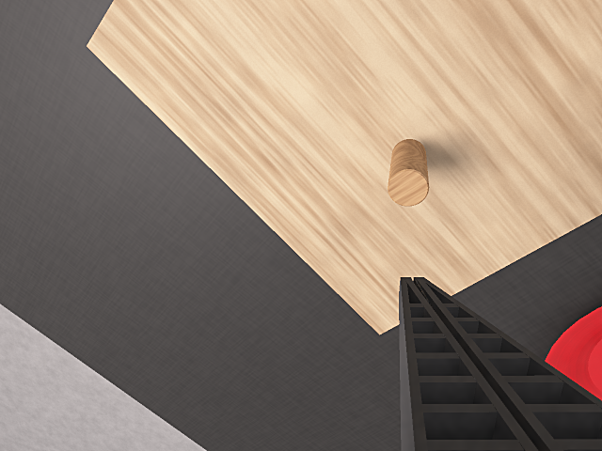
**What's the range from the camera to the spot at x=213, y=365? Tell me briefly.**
Depth: 48 cm.

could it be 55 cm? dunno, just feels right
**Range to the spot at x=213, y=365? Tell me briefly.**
Its depth is about 48 cm.

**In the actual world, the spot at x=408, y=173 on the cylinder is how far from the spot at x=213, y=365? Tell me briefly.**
That's roughly 33 cm.

